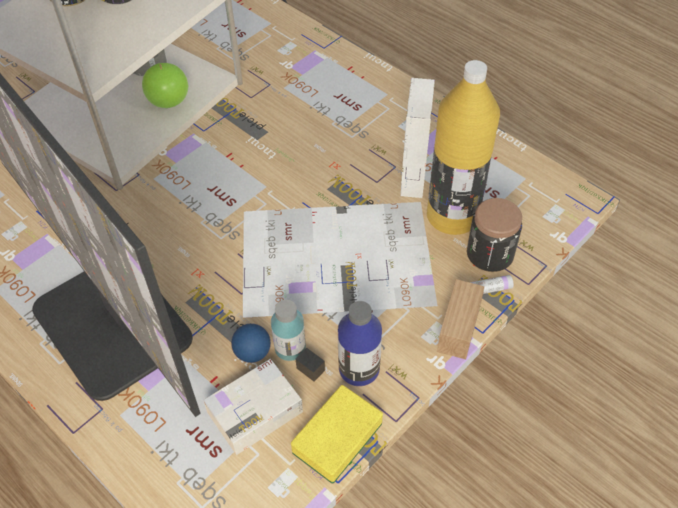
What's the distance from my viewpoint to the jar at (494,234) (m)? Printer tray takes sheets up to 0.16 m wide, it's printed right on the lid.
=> The jar at (494,234) sits about 1.206 m away.
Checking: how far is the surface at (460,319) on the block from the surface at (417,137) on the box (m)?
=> Straight line: 0.296 m.
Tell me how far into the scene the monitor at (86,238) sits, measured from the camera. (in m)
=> Maybe 0.94 m.
